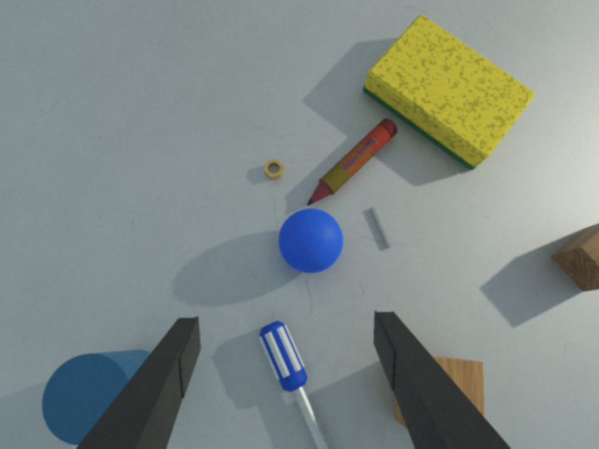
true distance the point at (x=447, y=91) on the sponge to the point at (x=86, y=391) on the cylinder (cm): 29
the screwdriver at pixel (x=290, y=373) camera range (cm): 27
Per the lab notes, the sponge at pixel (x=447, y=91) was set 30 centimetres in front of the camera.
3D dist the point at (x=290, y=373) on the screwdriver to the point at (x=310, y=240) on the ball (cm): 8
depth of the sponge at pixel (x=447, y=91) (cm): 30
